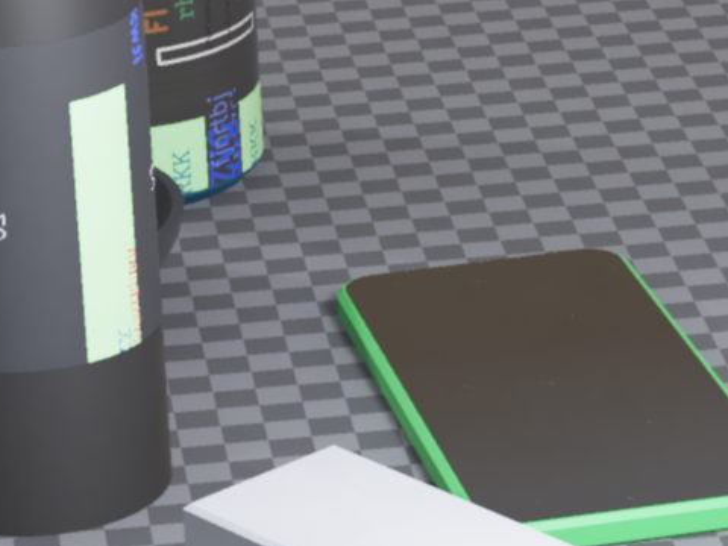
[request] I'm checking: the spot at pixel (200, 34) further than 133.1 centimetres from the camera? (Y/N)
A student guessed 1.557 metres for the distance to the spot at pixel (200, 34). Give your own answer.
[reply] N
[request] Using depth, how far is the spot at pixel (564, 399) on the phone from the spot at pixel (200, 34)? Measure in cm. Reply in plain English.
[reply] Just about 18.3 centimetres.
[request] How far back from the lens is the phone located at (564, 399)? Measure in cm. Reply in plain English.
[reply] The camera is 98.5 centimetres from the phone located at (564, 399).
